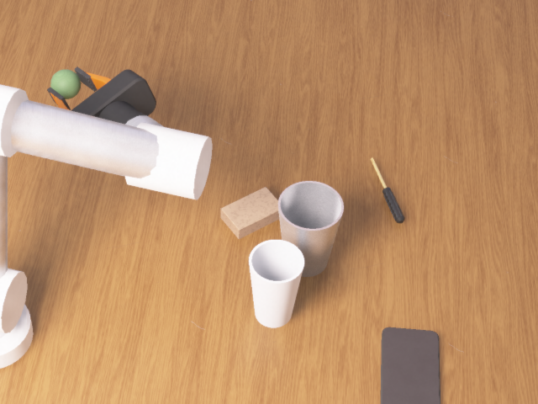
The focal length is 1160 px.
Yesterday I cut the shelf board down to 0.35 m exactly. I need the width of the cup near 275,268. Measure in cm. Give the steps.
Depth: about 144.8 cm
Edges: (251, 283), (298, 283)
Apparent size = 298 - 251 = 47 px
Real size = depth * apparent size / focal length = 144.8 * 47 / 1160 = 5.9 cm
